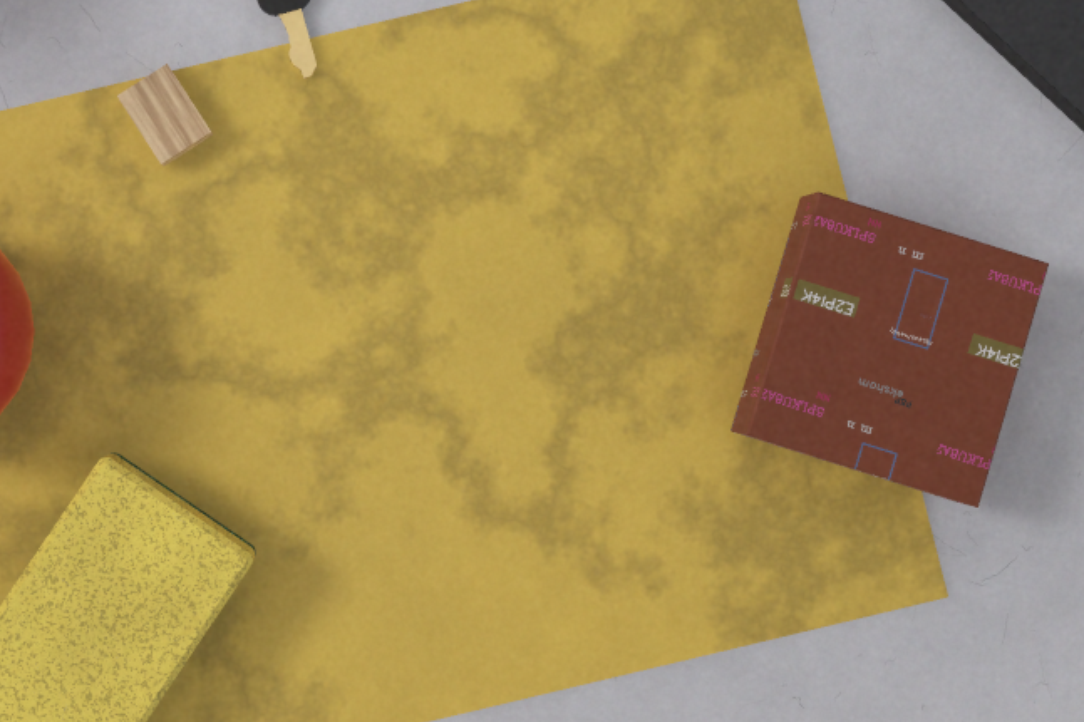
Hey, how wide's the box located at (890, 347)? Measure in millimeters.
~78 mm
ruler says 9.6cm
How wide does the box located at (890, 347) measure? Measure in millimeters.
96 mm
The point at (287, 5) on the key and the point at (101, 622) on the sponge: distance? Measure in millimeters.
~250 mm
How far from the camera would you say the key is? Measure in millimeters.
~829 mm
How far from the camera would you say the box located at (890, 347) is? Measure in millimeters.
~790 mm
